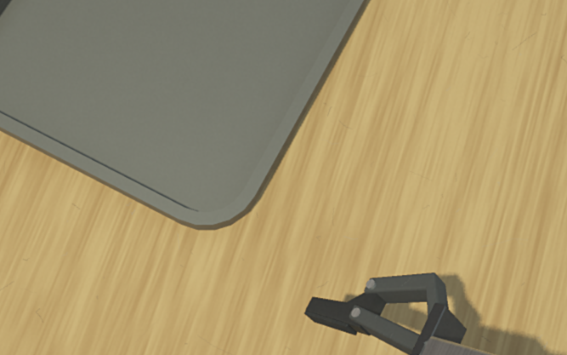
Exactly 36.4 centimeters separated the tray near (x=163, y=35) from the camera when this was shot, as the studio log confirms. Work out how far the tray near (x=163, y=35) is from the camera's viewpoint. 36.4 centimeters
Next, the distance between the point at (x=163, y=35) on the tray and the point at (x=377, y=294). about 17.4 centimeters
